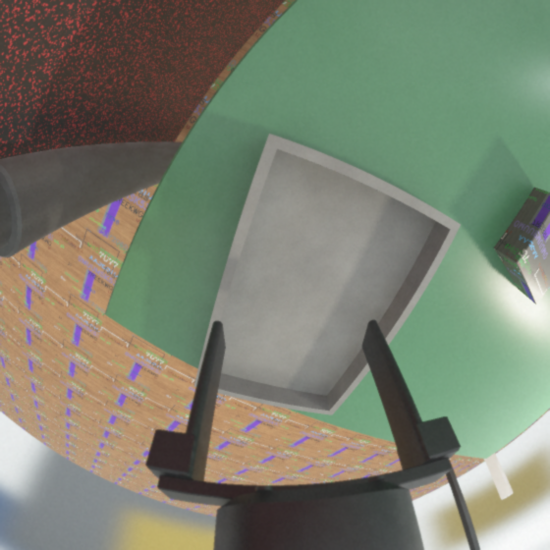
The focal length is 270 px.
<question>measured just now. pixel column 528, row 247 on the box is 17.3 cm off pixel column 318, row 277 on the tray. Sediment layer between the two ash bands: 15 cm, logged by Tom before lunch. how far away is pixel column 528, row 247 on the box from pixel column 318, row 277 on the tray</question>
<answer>Based on your figure, 17.3 cm.</answer>
